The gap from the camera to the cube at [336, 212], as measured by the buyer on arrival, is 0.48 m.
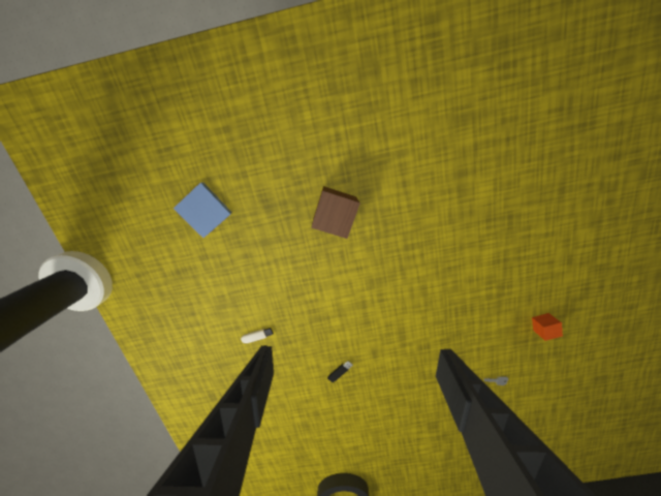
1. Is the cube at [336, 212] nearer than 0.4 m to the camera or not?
no
